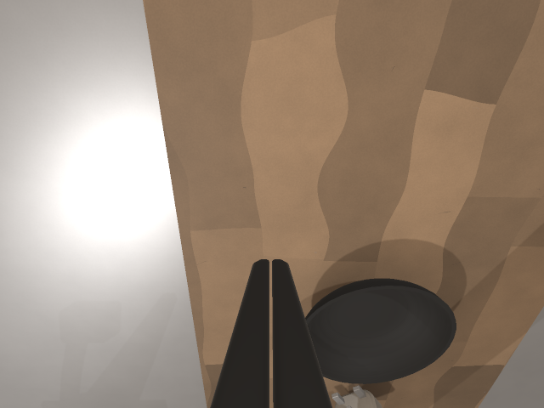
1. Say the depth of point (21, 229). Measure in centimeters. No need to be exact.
24 cm.
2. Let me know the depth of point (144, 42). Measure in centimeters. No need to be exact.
18 cm.
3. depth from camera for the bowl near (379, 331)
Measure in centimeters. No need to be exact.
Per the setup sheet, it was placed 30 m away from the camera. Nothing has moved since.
I think there's been a mix-up: it looks like 30 cm, not 30 m.
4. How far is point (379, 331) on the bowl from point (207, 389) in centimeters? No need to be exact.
17 cm.
